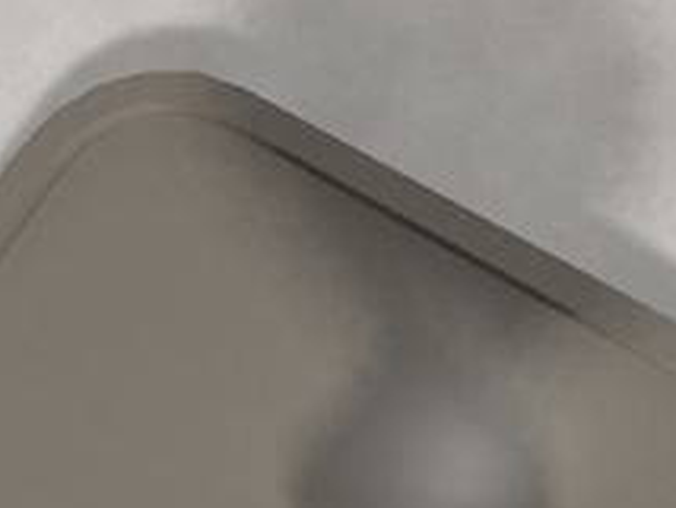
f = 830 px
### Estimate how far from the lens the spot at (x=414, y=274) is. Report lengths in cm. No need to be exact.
17 cm

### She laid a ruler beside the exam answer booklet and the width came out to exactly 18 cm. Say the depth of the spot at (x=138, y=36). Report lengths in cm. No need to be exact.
21 cm

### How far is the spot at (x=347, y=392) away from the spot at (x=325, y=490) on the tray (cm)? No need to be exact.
2 cm

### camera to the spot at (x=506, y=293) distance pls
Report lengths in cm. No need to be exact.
16 cm

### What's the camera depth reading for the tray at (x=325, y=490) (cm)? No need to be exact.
16 cm

